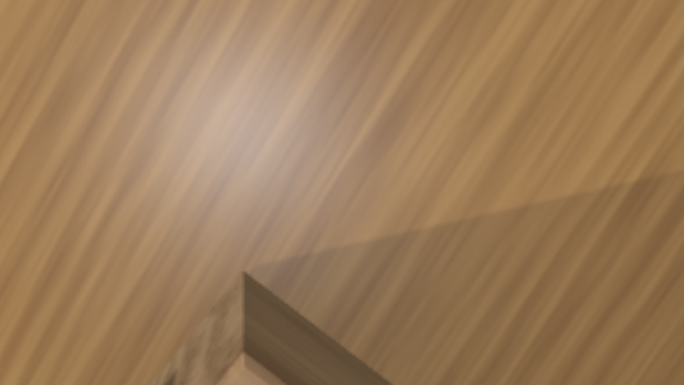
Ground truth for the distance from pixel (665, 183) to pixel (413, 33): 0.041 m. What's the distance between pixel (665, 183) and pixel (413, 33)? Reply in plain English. The answer is 0.041 m.
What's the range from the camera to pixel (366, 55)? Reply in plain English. 0.125 m from the camera.
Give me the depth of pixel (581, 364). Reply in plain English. 0.134 m from the camera.
